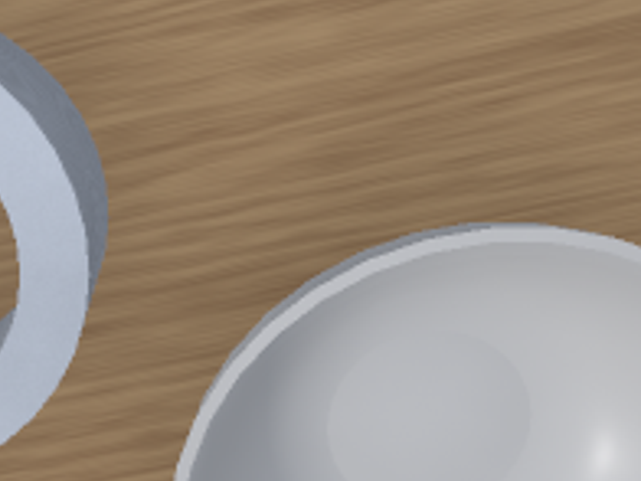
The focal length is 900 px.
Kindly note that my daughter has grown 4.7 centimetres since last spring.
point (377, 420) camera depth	25.4 centimetres
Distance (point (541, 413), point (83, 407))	12.7 centimetres
